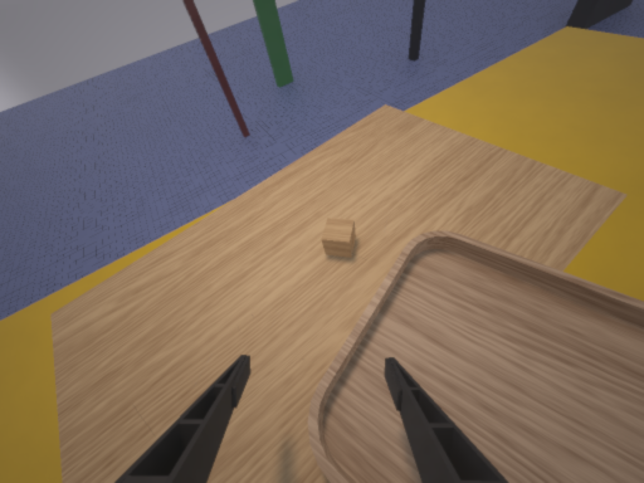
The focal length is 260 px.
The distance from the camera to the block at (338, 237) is 0.247 m.
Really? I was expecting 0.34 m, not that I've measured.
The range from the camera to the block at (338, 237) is 0.247 m.
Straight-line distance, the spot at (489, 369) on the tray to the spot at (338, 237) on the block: 0.155 m.
